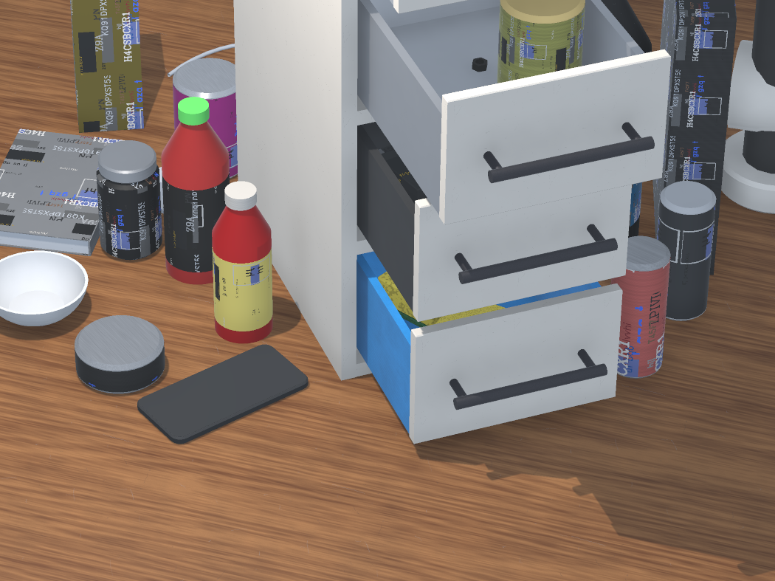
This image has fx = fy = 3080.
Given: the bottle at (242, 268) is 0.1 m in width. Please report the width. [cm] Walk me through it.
Actual size: about 10.0 cm (from the question)
There's nothing to calculate: the width is 10.0 cm.
